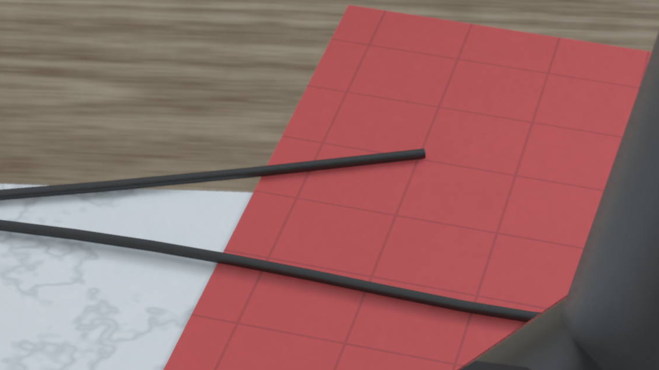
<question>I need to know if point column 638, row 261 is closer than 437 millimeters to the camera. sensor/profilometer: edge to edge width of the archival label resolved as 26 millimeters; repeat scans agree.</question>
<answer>yes</answer>
